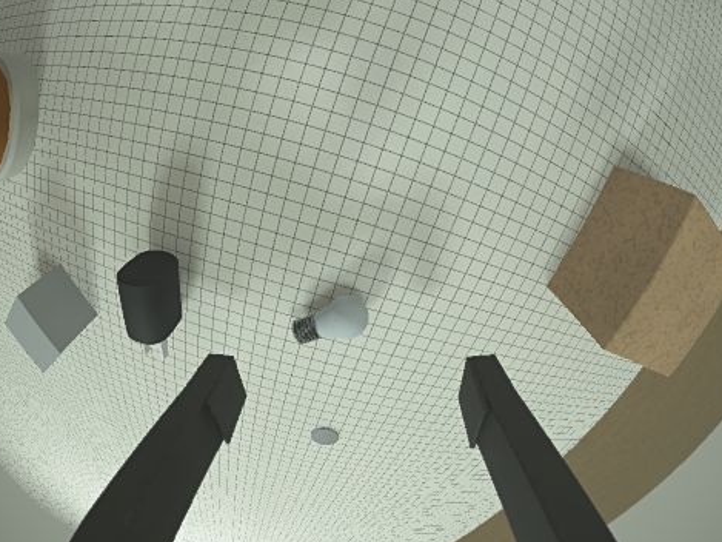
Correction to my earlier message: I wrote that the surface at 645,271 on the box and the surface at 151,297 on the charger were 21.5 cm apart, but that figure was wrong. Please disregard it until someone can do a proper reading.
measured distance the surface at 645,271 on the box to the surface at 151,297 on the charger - 22.6 cm
